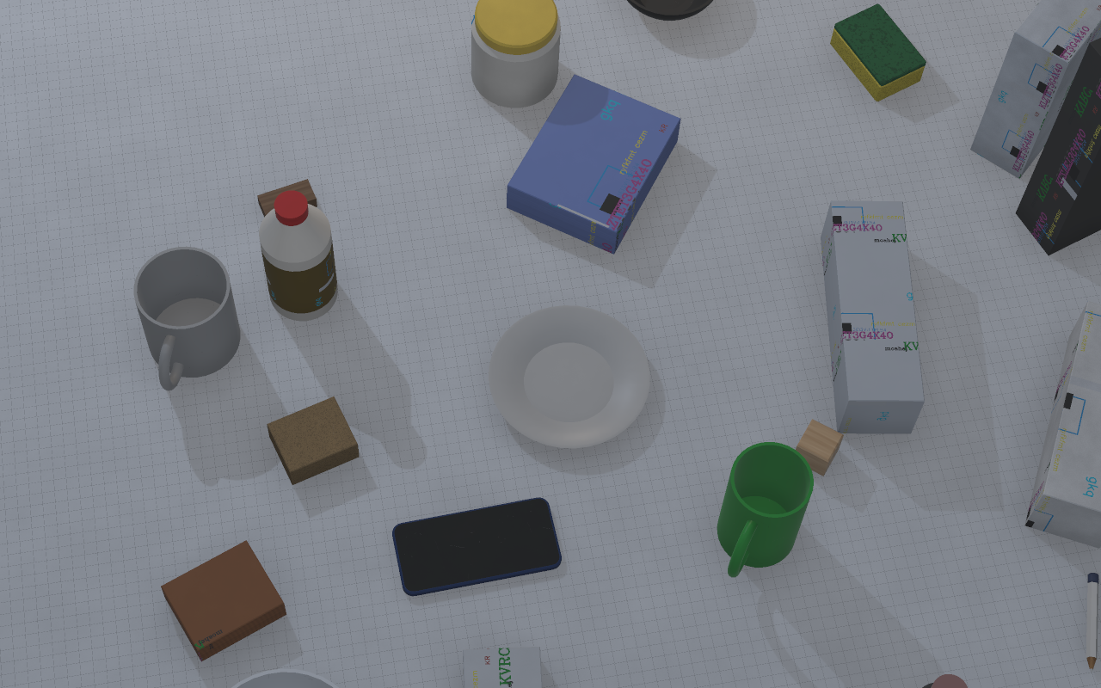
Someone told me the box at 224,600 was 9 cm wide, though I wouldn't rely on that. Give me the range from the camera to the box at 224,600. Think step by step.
Real size ~ 8.5 cm
Opposite edges: (180, 624), (267, 576)
Apparent size = sqrt((267 - 180)**2 + (624 - 576)**2) = 99 px
Focal length ~ 2020 px
Depth = focal length * real size / apparent size = 2020 * 8.5 / 99 = 173.4 cm
